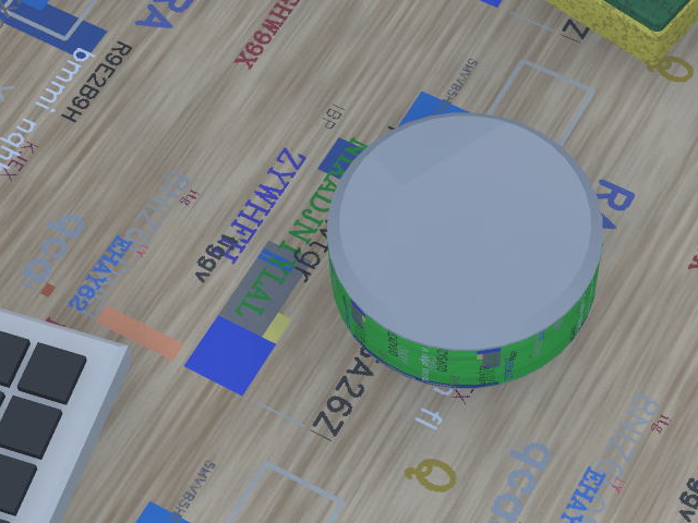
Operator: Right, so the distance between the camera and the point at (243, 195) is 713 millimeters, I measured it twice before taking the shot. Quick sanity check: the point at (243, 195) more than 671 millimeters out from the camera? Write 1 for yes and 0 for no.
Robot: 1
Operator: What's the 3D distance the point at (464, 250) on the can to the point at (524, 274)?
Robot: 23 millimeters
